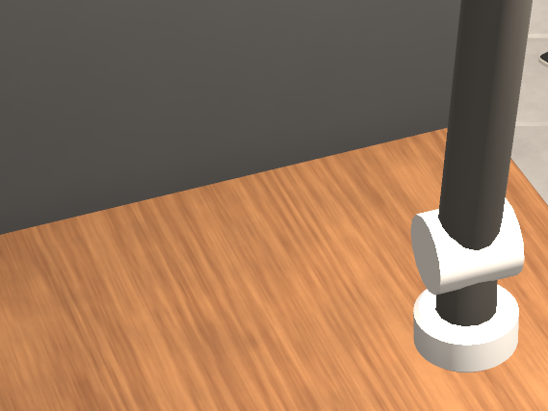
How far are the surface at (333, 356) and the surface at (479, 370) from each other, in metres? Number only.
0.11
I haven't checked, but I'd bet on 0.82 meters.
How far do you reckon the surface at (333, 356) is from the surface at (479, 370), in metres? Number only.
0.11
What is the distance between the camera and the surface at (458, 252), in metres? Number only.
1.54
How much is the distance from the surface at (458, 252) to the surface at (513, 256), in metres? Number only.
0.04
